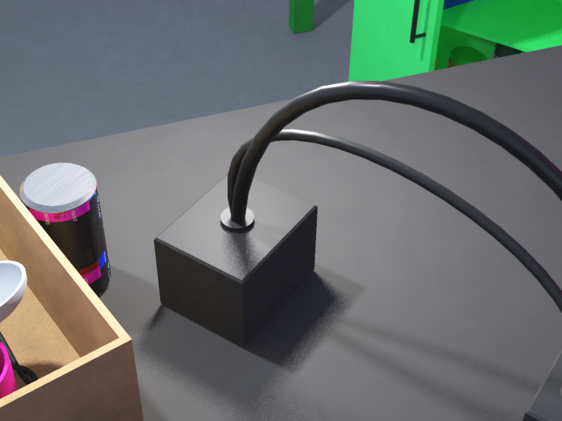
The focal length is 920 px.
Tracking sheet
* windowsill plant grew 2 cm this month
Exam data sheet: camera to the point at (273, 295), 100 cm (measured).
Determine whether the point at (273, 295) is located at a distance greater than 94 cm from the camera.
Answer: yes
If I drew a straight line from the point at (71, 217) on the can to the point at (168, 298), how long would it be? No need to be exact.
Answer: 15 cm
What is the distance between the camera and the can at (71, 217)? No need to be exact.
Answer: 95 cm
